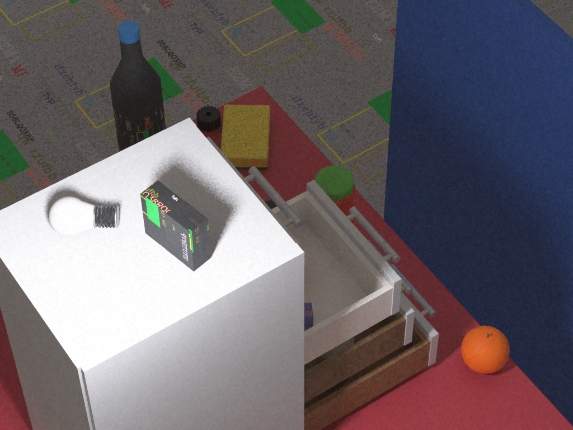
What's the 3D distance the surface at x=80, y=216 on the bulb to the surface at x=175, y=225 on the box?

~0.12 m

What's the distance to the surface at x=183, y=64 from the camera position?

~3.45 m

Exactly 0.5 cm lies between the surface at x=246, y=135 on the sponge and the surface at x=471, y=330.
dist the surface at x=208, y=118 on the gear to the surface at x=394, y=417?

~0.61 m

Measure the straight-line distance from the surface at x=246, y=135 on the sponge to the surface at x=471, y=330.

Roughly 0.5 m. The 0.5 cm figure must have the wrong number or unit.

